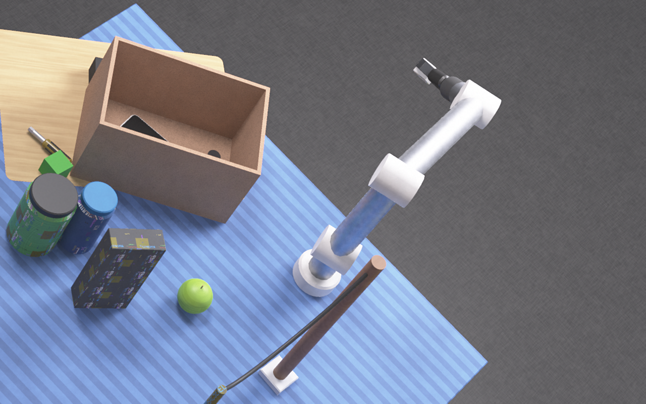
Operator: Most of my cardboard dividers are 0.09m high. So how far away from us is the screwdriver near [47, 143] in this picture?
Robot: 3.11m
